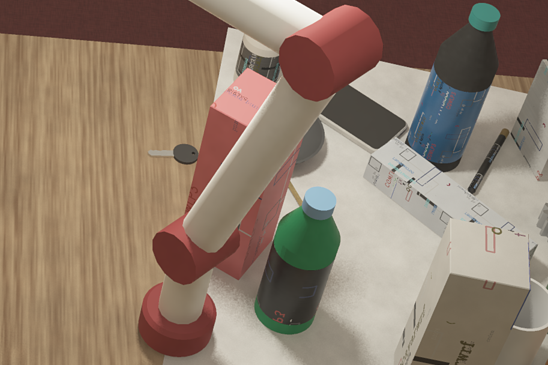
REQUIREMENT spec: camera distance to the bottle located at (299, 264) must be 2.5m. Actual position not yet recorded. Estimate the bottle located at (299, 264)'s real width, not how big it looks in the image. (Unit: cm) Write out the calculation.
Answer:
Depth ≈ 150.6 cm
Endpoints: (270, 249), (331, 270)
Size in the image = √((331 - 270)² + (270 - 249)²) = 65 px
Focal length ≈ 1590 px
Actual size = depth × size in the image / focal length = 150.6 × 65 / 1590 = 6.2 cm
